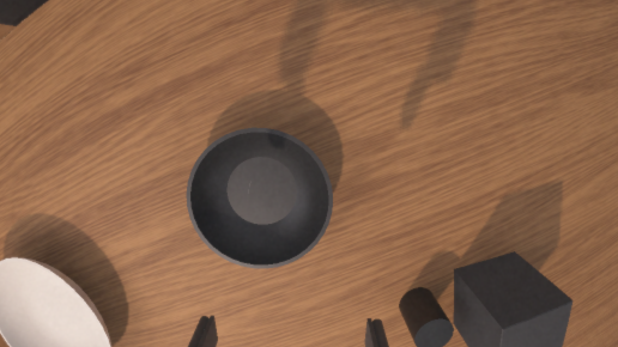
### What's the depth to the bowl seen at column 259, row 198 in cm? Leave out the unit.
27.1

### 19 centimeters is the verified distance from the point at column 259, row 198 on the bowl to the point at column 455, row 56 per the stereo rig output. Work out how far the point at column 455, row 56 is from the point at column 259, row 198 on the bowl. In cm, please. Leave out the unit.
19

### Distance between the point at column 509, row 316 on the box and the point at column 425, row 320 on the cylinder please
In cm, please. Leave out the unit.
6.7

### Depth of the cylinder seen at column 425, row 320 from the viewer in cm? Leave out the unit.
25.6

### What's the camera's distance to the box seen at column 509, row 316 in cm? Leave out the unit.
21.7

